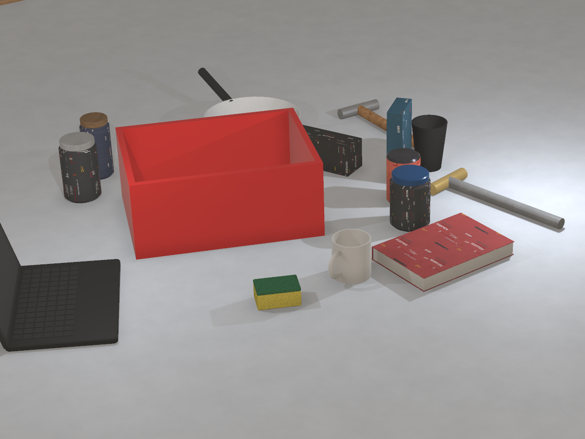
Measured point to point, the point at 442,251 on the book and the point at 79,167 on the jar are 0.83 meters apart.
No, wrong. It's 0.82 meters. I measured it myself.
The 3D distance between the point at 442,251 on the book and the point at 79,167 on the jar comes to 0.82 meters.
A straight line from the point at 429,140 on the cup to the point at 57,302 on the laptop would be 0.93 meters long.
